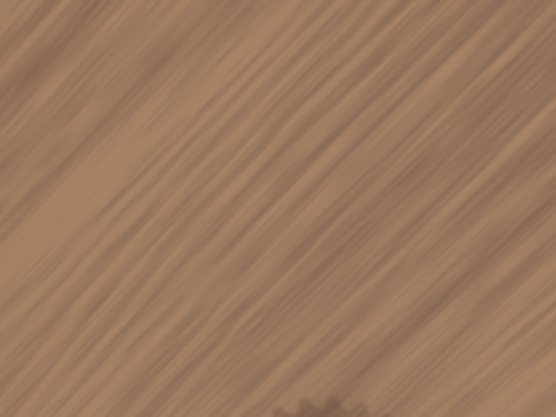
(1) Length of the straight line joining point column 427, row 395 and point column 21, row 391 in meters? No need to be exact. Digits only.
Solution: 0.08
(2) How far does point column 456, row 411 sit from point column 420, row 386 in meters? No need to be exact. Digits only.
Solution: 0.01
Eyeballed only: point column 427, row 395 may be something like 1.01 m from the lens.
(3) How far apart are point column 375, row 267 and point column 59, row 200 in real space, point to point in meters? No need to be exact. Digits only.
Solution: 0.06
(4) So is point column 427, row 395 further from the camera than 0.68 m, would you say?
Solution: Nope
